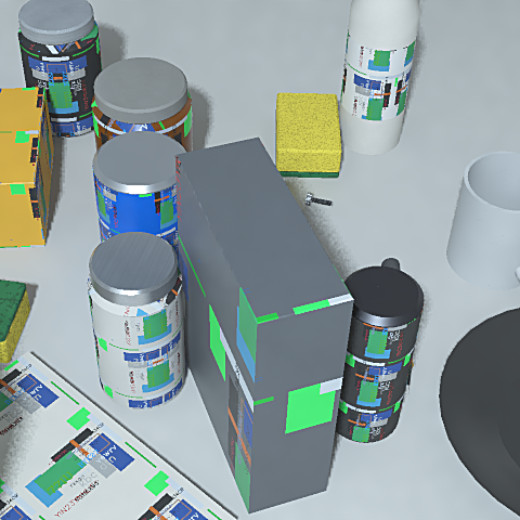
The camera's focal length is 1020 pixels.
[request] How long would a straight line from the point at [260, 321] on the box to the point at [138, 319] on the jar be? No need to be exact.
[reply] 14 cm.
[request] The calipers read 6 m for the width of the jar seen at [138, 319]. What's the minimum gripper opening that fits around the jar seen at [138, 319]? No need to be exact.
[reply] About 6 cm, going by the photo. Is 6 m a typo?
